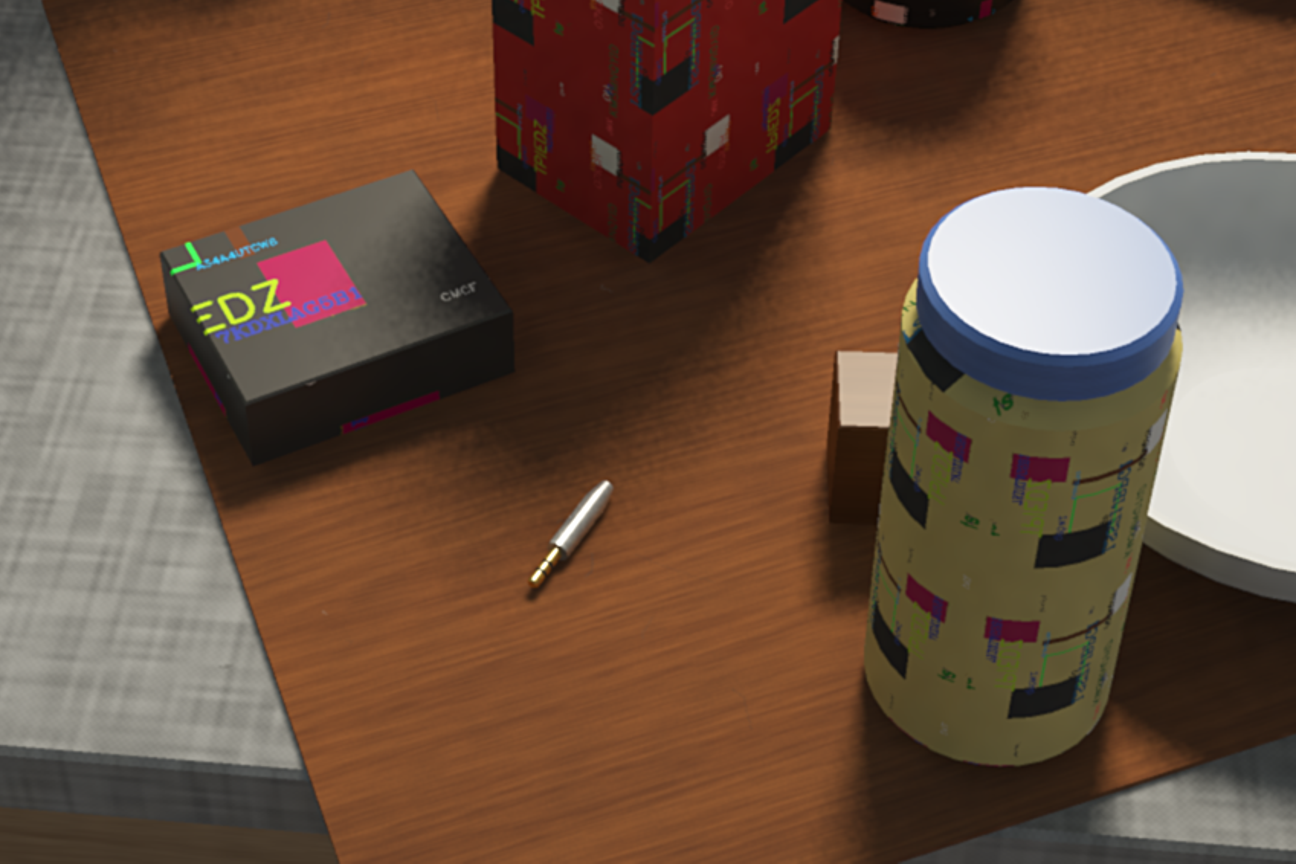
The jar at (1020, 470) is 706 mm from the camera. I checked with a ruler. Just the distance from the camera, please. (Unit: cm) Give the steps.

Distance ≈ 70.6 cm (given)
So the depth is 70.6 cm.
